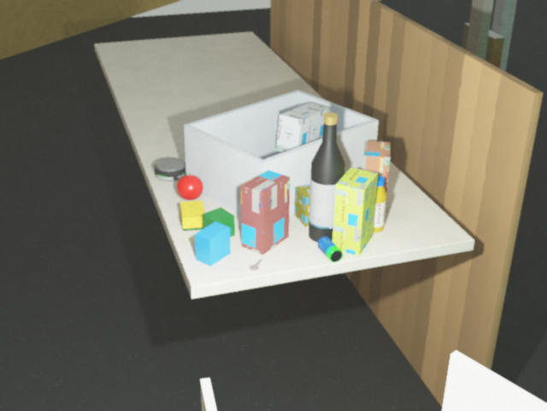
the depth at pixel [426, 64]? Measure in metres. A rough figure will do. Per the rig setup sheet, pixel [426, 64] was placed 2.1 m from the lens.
2.1 m

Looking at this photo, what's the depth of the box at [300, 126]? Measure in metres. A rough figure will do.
1.9 m

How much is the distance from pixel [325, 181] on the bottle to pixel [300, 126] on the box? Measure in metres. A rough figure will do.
0.3 m

